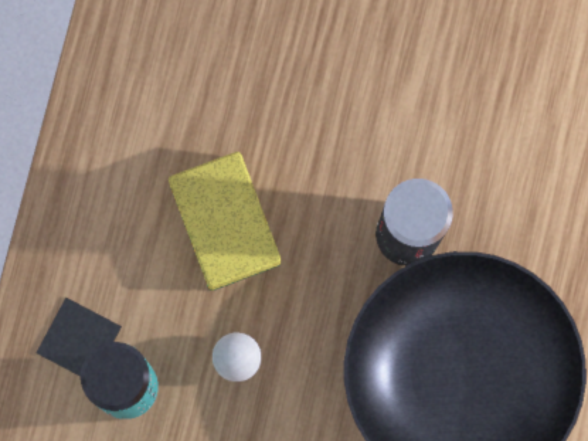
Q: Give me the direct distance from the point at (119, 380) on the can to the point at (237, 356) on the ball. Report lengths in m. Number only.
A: 0.13
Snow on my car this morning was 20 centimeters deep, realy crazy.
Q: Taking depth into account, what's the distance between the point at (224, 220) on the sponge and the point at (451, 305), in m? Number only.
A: 0.2
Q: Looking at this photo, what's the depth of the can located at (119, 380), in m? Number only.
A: 1.62
